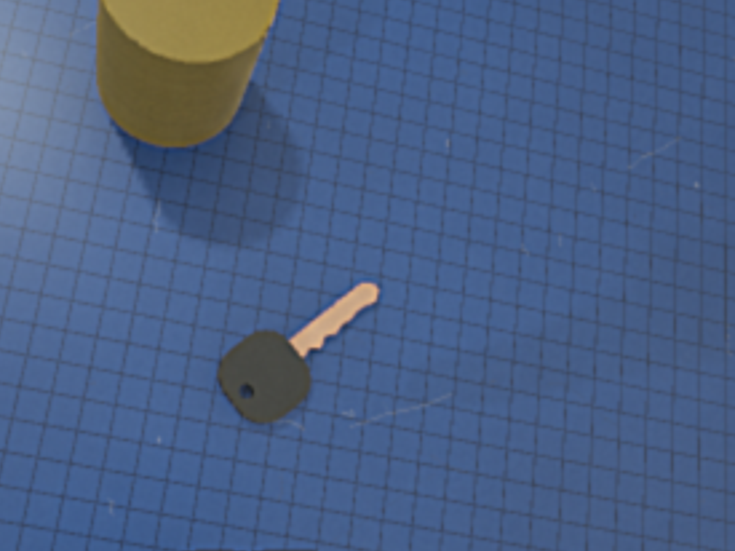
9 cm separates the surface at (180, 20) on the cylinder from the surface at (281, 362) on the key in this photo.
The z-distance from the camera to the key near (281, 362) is 19 cm.
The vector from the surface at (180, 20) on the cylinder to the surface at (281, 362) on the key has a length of 9 cm.
